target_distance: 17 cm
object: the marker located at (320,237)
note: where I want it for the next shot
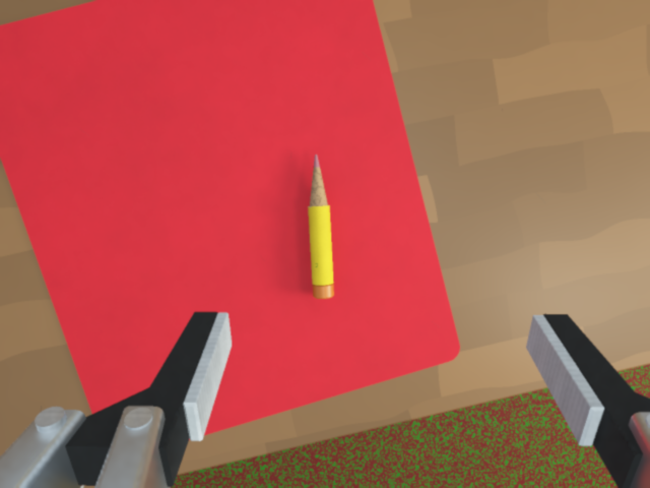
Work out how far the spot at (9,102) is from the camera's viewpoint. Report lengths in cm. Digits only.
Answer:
32.1
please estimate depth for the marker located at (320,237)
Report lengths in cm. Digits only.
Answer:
33.1
